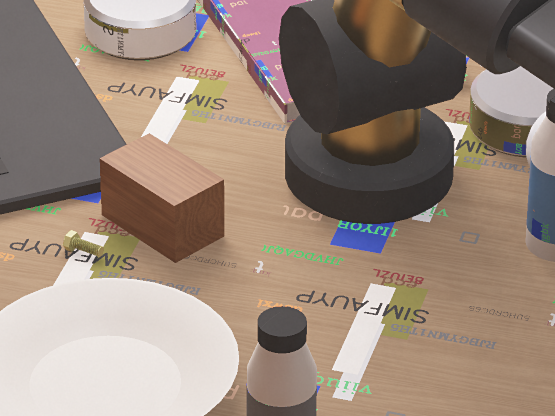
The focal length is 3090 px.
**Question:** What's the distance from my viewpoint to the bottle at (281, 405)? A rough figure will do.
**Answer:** Maybe 1.9m.

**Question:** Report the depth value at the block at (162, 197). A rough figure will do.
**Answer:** It's 2.1m away.

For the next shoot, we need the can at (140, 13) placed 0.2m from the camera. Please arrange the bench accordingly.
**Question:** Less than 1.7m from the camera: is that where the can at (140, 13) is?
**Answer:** No

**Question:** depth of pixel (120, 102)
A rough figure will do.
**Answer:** Estimated at 2.3m.

